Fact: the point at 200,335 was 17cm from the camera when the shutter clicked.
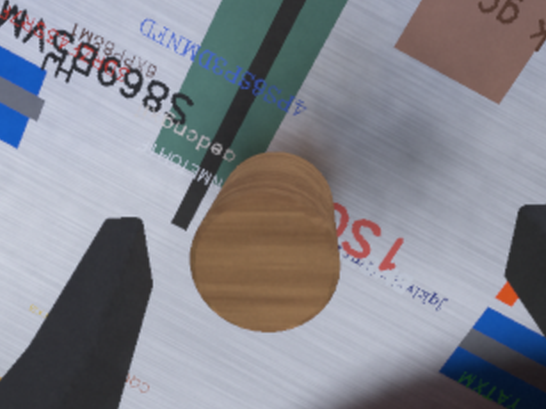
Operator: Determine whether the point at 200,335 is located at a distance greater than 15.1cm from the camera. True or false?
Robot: True.
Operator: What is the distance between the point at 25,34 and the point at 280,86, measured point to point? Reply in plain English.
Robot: I get 7.3cm.
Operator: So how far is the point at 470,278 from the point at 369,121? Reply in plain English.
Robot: Straight line: 5.5cm.
